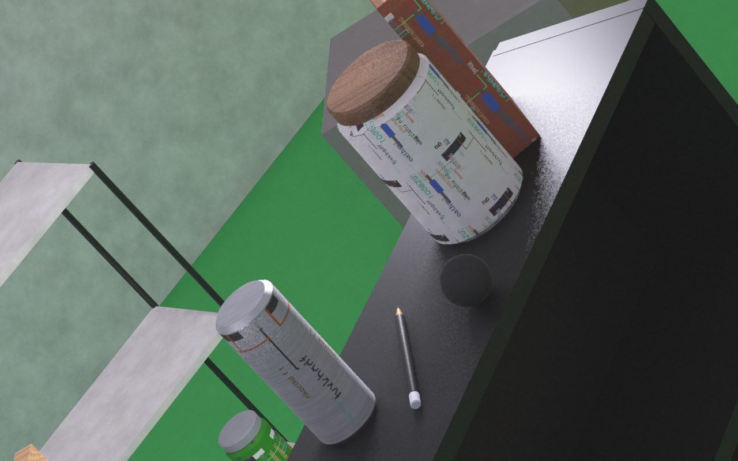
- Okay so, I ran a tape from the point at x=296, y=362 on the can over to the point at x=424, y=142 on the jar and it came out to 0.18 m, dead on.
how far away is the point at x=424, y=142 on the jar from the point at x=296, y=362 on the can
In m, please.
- 0.18 m
